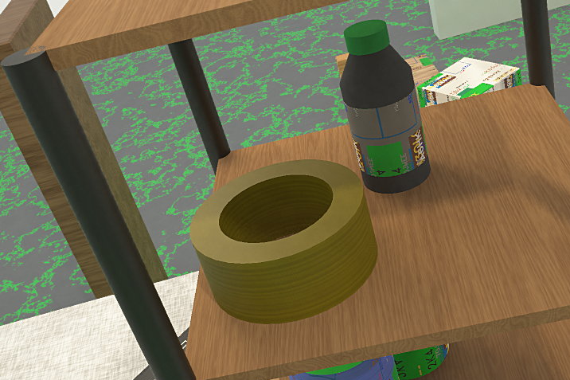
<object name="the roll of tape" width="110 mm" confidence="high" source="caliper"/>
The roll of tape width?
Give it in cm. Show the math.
Physical span ≈ 11.0 cm (given)
So the width is 11.0 cm.
